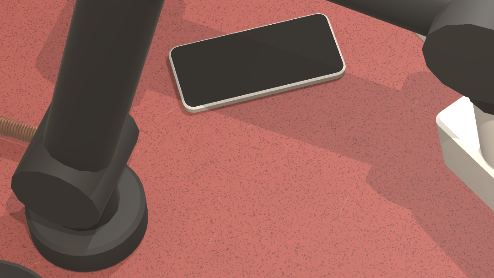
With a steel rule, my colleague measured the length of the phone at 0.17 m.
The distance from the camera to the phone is 1.91 m.
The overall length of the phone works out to 0.17 m.
